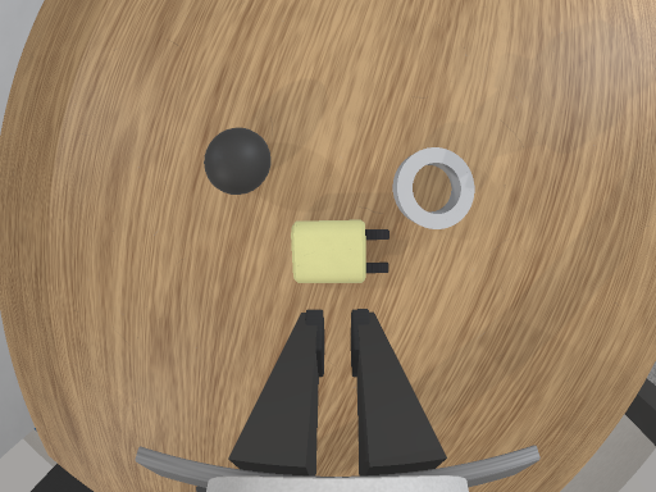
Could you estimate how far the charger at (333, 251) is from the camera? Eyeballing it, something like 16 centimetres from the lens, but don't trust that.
18.3 centimetres

